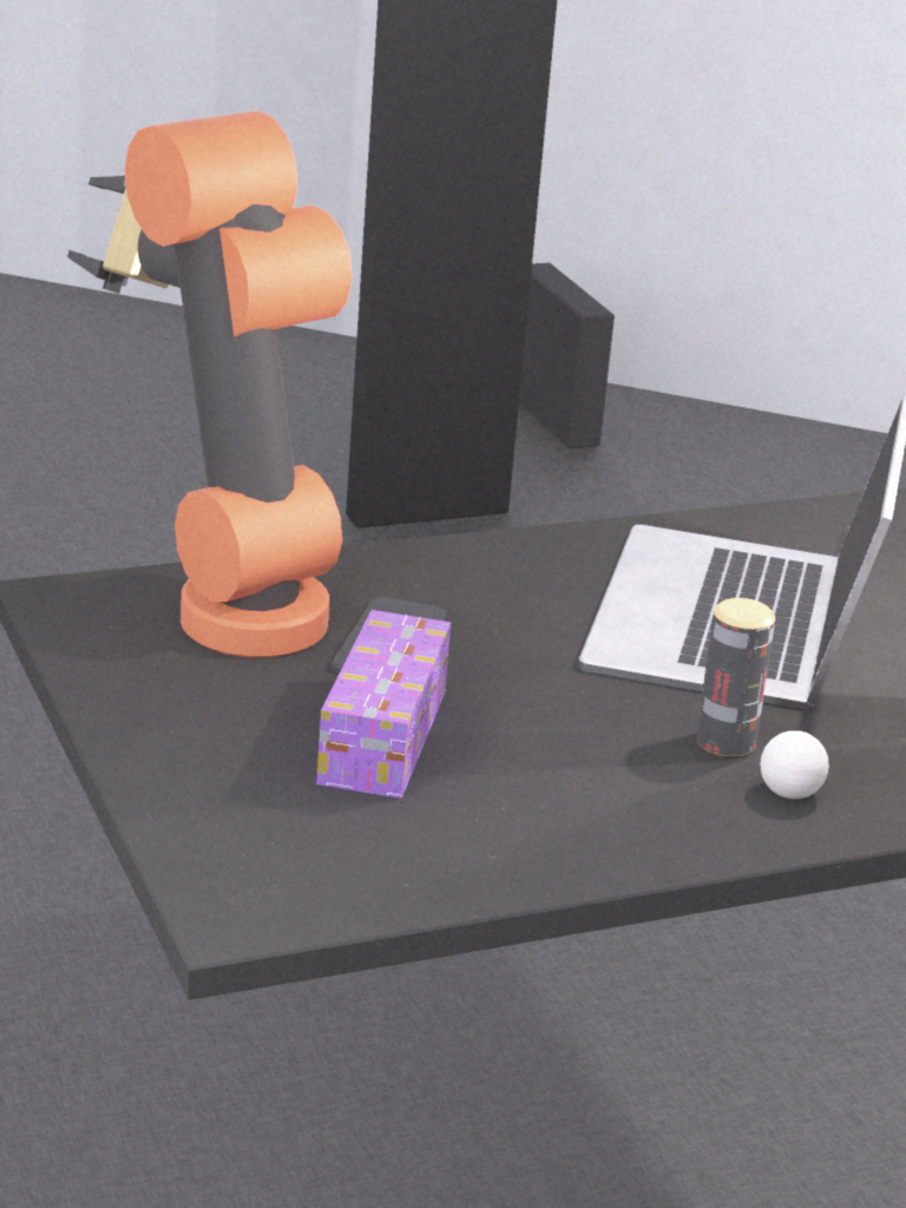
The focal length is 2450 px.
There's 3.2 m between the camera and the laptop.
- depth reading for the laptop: 3.2 m
